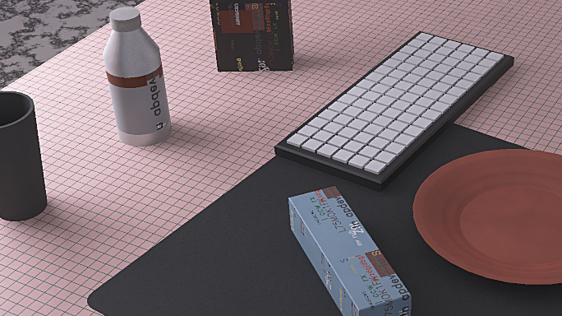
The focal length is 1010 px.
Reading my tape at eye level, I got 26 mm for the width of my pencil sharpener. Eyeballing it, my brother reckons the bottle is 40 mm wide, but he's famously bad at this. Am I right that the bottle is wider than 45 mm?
yes
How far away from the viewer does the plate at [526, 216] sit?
961 mm
